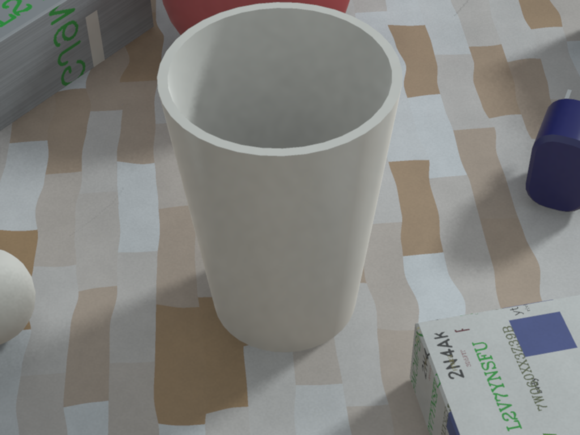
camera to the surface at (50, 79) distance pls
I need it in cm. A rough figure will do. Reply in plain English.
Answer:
Roughly 48 cm.
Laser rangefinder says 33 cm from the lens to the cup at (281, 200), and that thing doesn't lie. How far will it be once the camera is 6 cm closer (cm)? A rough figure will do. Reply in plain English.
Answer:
That would be 27 cm.
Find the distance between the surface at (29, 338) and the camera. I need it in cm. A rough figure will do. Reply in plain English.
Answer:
The depth is 40 cm.
